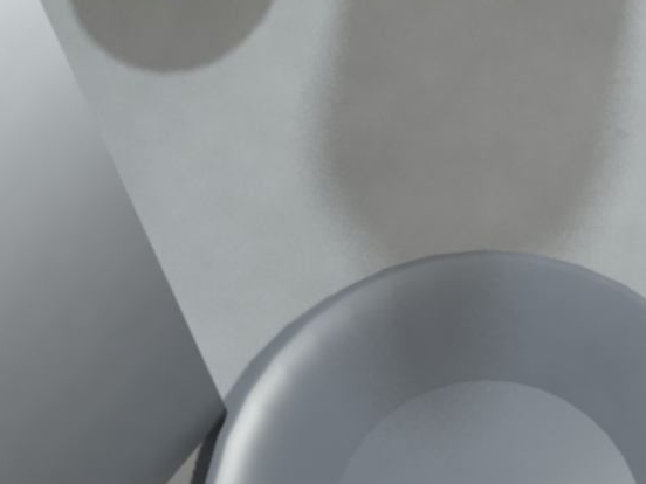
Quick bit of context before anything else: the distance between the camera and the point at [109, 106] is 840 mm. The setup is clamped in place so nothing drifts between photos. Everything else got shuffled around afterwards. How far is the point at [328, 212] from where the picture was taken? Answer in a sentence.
The camera is 832 mm from the point at [328, 212].
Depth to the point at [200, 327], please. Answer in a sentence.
It's 828 mm away.
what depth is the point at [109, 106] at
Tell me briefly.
840 mm, going by the figure you gave.
